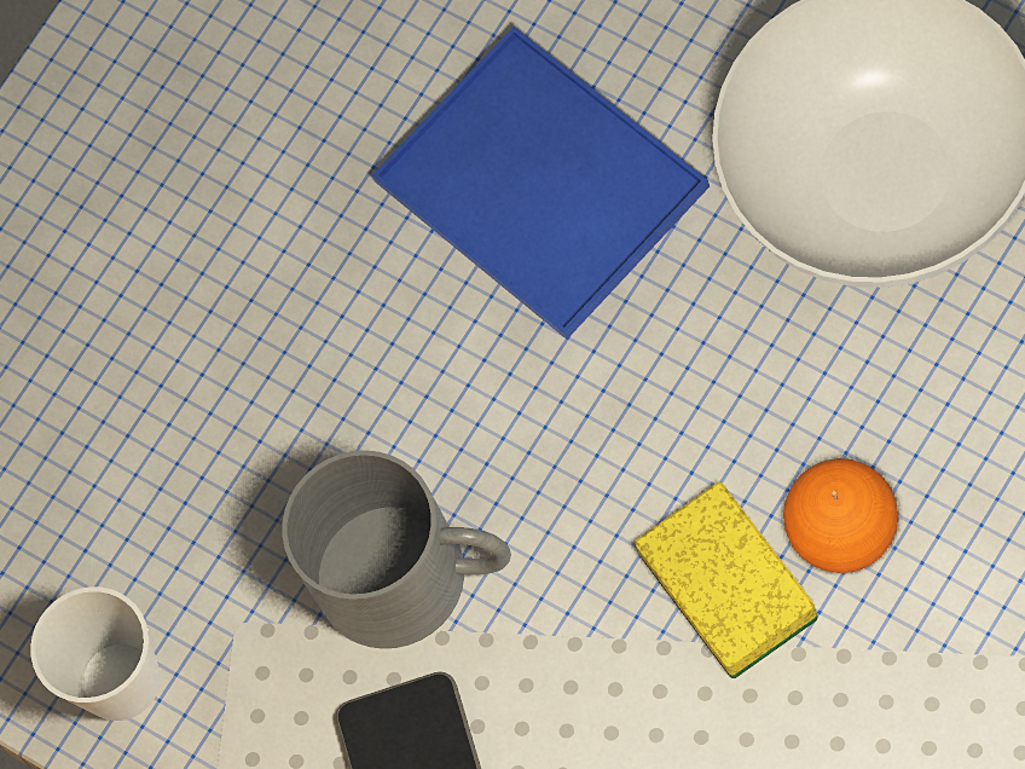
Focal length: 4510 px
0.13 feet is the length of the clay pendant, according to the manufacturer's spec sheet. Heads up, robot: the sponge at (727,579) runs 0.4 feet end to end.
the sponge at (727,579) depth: 10.5 feet
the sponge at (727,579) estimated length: 0.4 feet
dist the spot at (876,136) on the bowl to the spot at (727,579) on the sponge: 1.2 feet
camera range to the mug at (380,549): 10.7 feet
